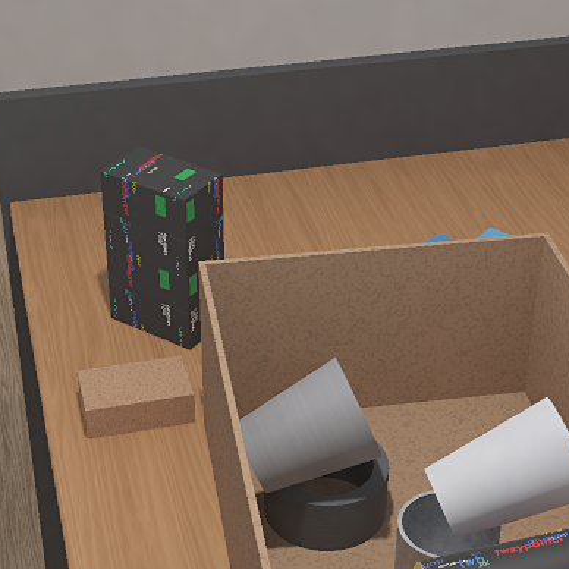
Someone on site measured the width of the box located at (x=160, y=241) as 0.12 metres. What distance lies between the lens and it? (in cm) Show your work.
Actual span ≈ 12.0 cm, as given
Edge pixels: (107, 250), (224, 246)
Apparent span = √((224 − 107)² + (250 − 246)²) = 117 px
Focal length ≈ 1390 px
Distance from the camera = focal length × actual span / apparent span = 1390 × 12.0 / 117 = 142.6 cm
